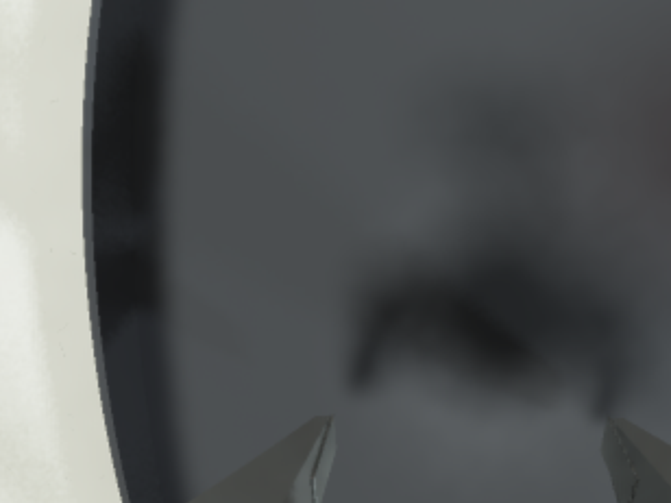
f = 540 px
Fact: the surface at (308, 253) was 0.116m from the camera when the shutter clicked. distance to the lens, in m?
0.116m
